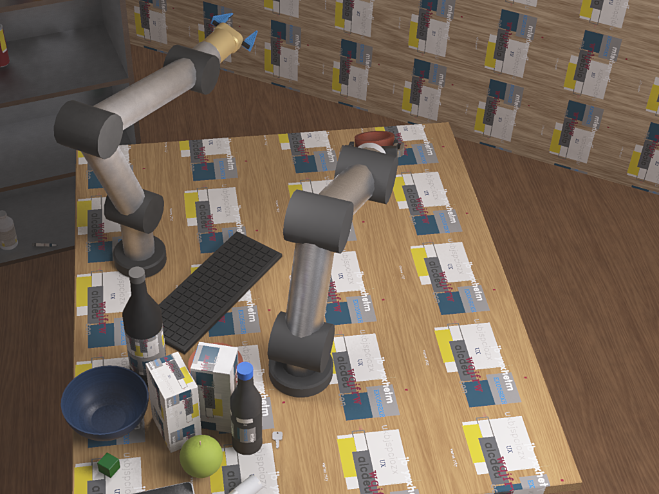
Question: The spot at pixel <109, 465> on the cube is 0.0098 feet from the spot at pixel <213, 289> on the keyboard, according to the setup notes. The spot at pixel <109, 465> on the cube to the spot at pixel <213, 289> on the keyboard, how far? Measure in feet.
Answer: Roughly 1.6 feet. The 0.0098 feet figure must have the wrong number or unit.

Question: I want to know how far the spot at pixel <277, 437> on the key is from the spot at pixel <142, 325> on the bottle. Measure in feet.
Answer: approx. 1.1 feet

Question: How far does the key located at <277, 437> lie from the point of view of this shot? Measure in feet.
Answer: approx. 7.2 feet

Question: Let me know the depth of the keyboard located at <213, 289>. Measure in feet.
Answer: approx. 8 feet

